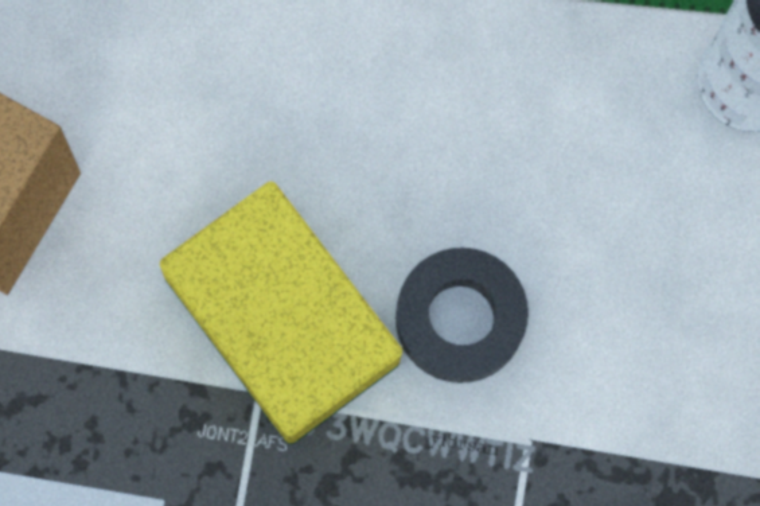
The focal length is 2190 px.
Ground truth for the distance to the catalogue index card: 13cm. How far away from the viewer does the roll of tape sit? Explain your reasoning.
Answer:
Actual size ≈ 6.3 cm
Opposite edges: (396, 315), (527, 315)
Apparent size = 527 - 396 = 131 px
Depth = focal length · actual size / apparent size = 2190 · 6.3 / 131 = 105.3 cm
